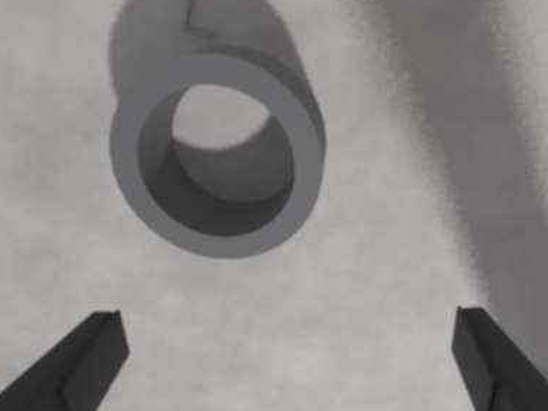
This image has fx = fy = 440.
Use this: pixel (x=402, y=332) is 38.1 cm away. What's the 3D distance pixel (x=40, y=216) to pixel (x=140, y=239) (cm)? 8 cm
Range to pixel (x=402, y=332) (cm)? 38.1 cm
